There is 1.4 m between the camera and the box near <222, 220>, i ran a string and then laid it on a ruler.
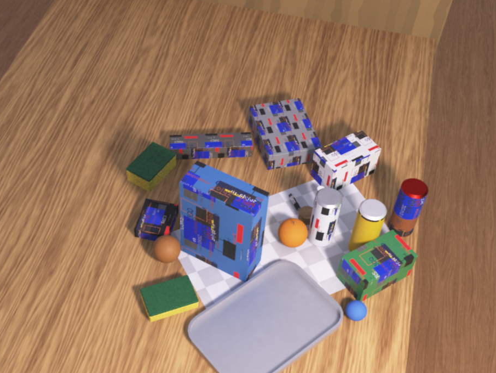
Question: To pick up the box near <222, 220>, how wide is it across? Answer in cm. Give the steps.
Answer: Depth = 140.0 cm (from the question)
Opposite edges: (180, 203), (263, 240)
Span in the image = √((263 − 180)² + (240 − 203)²) = 91 px
Focal length ≈ 710 px
Real span = depth × span in the image ÷ focal length = 140.0 × 91 ÷ 710 = 17.9 cm
